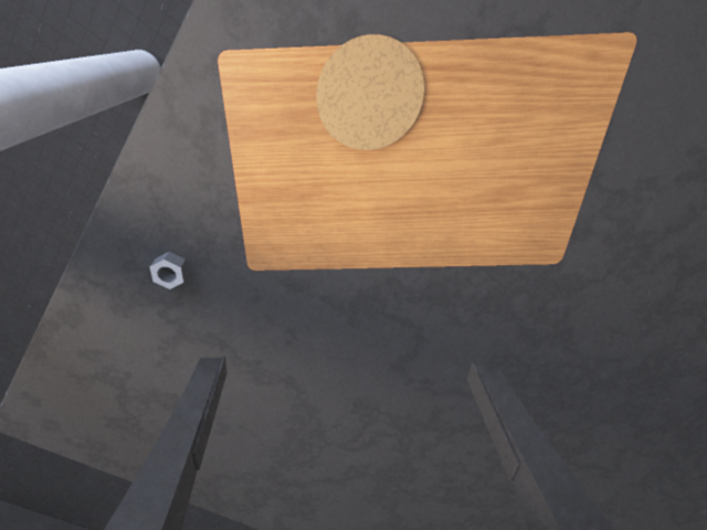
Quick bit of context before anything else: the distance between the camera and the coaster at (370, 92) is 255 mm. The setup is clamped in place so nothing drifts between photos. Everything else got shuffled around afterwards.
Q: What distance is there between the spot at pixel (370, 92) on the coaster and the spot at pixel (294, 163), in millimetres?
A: Roughly 70 mm
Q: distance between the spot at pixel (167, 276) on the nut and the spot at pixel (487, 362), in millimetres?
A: Roughly 307 mm
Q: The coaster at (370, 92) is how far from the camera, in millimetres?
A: 255 mm
